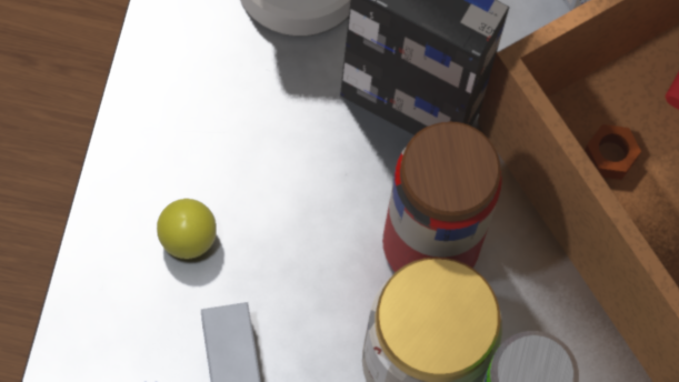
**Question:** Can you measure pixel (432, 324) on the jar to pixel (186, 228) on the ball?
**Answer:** Approximately 0.19 m

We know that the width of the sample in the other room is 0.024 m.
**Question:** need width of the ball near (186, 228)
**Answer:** Approximately 0.04 m

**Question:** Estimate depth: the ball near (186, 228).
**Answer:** Approximately 1.34 m

